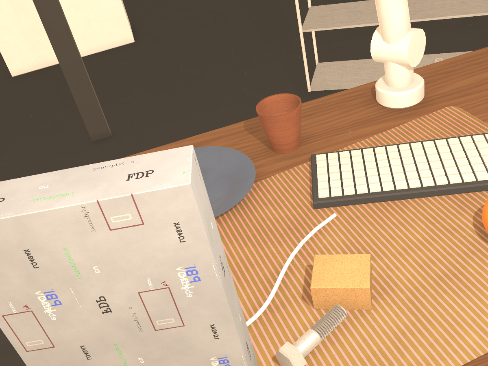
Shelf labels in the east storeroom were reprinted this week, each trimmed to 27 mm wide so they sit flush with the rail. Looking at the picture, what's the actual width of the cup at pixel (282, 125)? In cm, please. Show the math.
Depth: about 95.9 cm
Edges: (261, 123), (301, 123)
Span in the image = 301 - 261 = 40 px
Focal length: about 570 px
Real span = depth * span in the image / focal length = 95.9 * 40 / 570 = 6.7 cm
